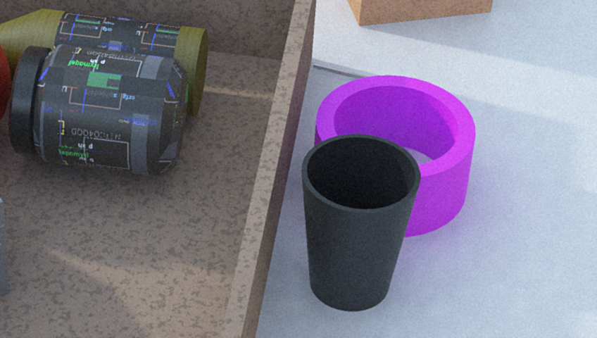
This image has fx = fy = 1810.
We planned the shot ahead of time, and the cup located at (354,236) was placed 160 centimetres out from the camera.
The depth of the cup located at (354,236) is 160 centimetres.
